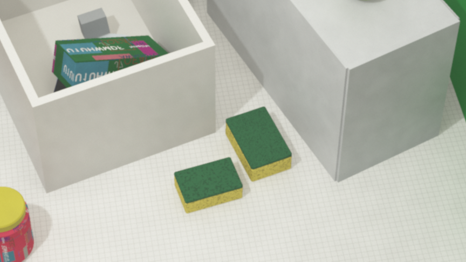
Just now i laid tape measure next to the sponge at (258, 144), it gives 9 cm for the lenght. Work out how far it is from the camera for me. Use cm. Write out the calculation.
Real size: about 9.0 cm (from the question)
Opposite edges: (242, 113), (275, 174)
Apparent size = sqrt((275 - 242)^2 + (174 - 113)^2) = 69 px
Focal length: about 1420 px
Depth = focal length * real size / apparent size = 1420 * 9.0 / 69 = 185.2 cm
